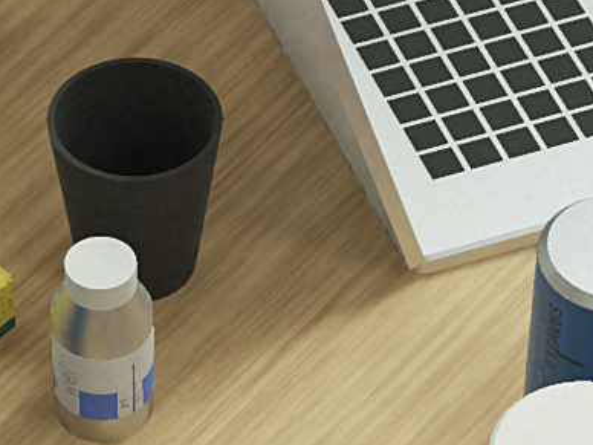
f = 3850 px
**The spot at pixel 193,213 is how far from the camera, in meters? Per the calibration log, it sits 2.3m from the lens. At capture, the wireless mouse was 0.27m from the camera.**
2.3m.

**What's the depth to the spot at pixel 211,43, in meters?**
2.51m.

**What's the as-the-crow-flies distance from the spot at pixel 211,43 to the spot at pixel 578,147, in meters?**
0.26m.

